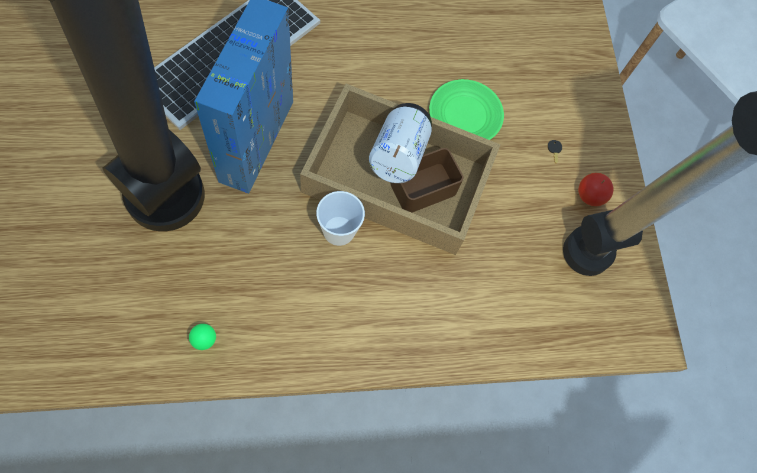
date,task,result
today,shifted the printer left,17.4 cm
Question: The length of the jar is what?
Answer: Around 14.6 cm, longest side.

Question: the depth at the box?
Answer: Roughly 101.5 cm.

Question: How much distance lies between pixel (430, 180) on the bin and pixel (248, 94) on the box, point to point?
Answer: About 39.6 cm, straight-line.

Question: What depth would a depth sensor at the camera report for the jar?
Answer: Around 111.6 cm.

